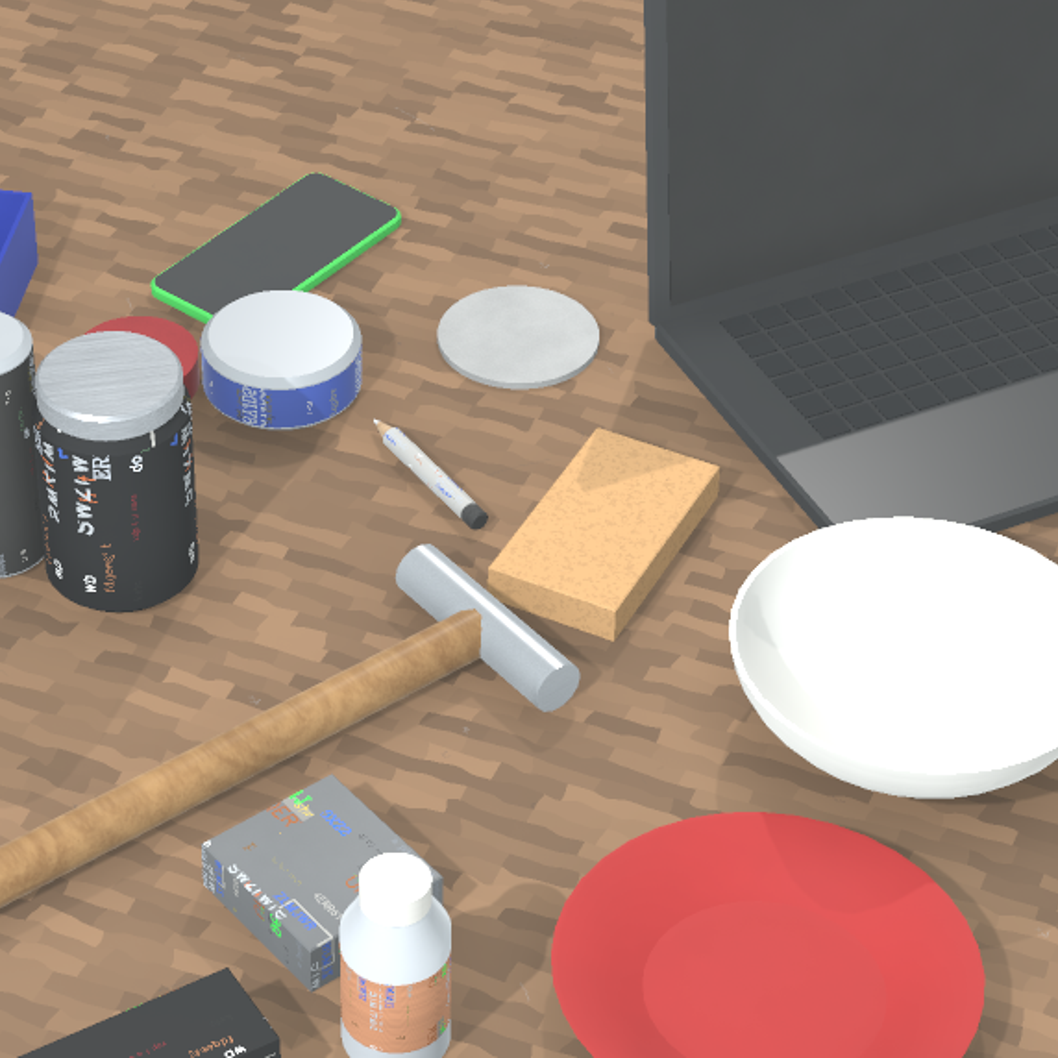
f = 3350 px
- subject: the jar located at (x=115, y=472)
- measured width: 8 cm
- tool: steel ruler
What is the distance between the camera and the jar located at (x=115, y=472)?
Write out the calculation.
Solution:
True size ~ 8.0 cm (as stated)
Endpoints: (37, 475), (194, 467)
Size in pixels = sqrt((194 - 37)**2 + (475 - 467)**2) = 157 px
Depth = focal length * true size / size in pixels = 3350 * 8.0 / 157 = 170.7 cm
